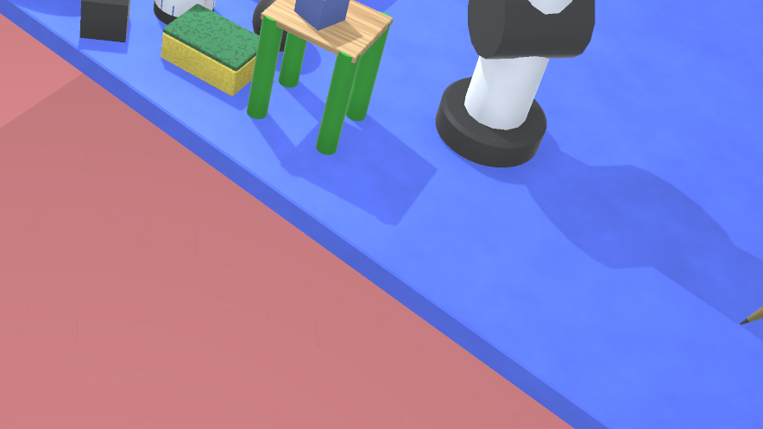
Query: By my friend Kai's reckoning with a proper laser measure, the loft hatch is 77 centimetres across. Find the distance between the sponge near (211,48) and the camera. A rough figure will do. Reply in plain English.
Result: The camera depth at the sponge near (211,48) is 116 centimetres.
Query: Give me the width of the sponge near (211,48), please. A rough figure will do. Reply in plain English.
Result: The sponge near (211,48) measures 7 centimetres across.
